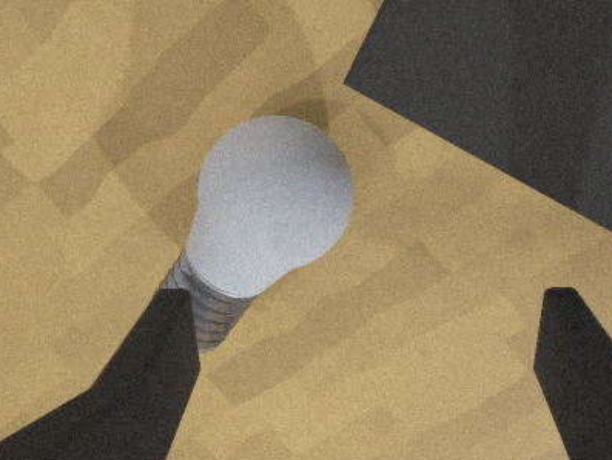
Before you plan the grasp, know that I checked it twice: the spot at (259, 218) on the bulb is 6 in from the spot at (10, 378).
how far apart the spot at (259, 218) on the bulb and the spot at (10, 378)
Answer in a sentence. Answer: A straight line from the spot at (259, 218) on the bulb to the spot at (10, 378) would be 6 in long.
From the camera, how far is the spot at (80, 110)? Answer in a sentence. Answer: The distance between the lens and the spot at (80, 110) is 7.6 in.
